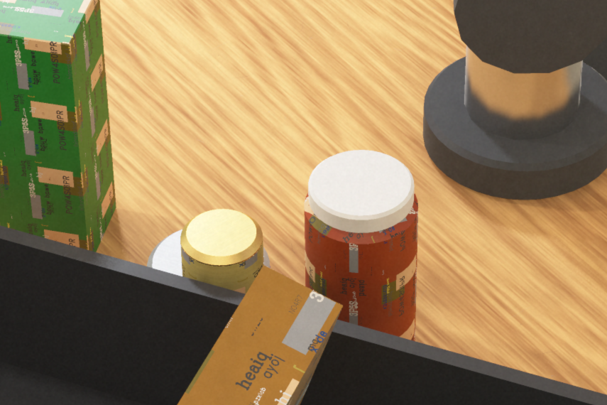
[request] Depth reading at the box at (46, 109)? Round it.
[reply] 1.7 metres.
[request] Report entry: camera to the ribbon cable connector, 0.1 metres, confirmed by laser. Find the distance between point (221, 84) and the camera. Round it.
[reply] 2 metres.
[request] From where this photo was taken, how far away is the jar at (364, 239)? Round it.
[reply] 1.7 metres.
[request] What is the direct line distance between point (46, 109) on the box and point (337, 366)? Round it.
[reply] 0.3 metres.
